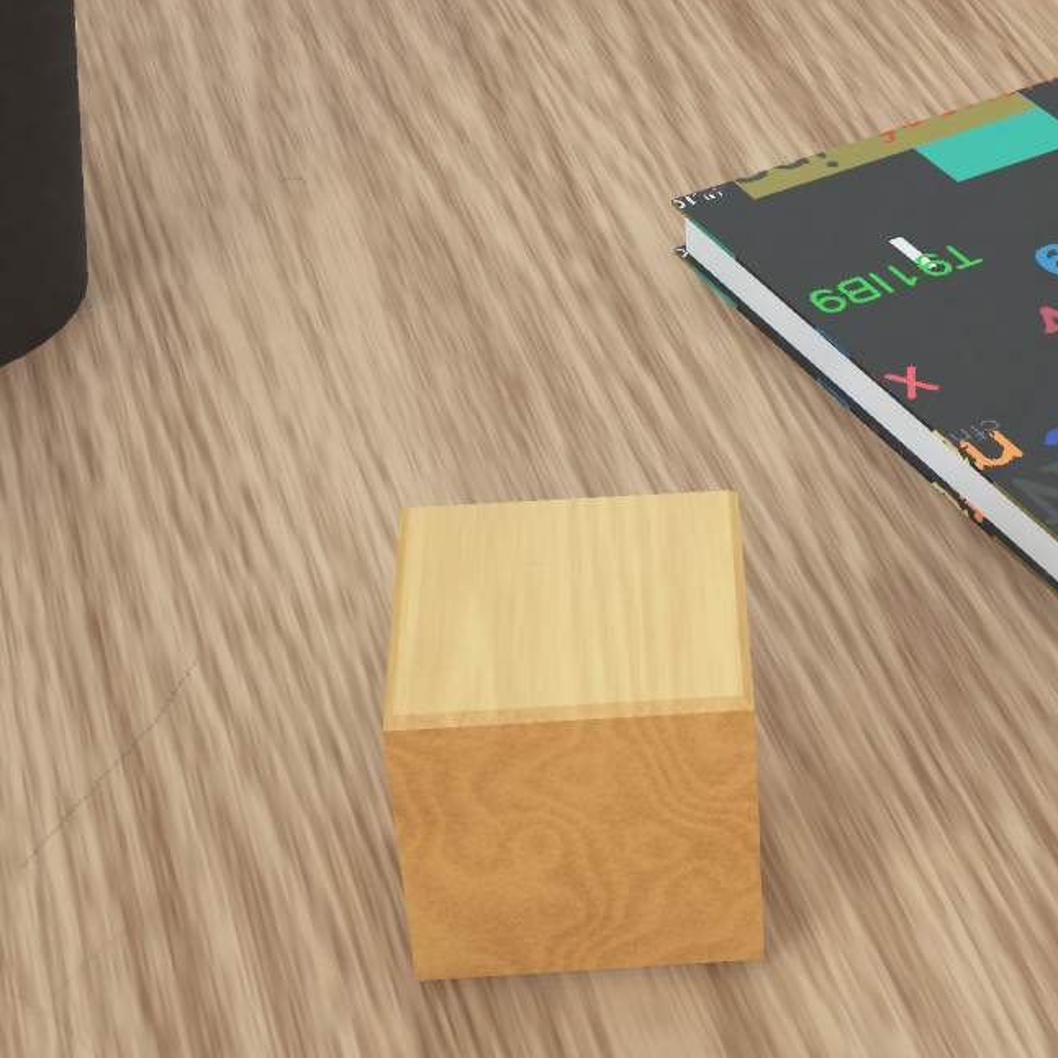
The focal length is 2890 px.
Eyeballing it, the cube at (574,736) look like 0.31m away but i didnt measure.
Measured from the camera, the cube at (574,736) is 0.347m away.
